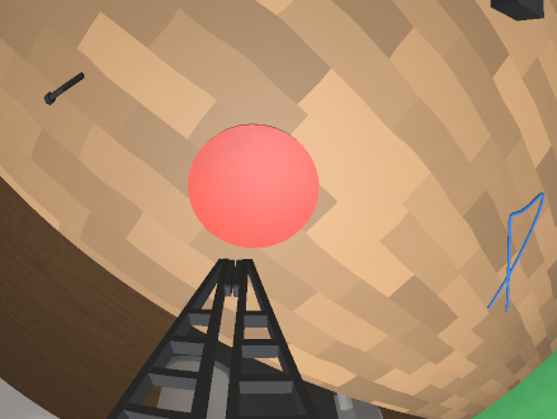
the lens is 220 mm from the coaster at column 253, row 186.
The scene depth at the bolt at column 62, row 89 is 173 mm.
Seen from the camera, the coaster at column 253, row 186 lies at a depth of 220 mm.
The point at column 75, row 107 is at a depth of 187 mm.
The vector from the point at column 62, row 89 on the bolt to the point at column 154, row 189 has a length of 116 mm.
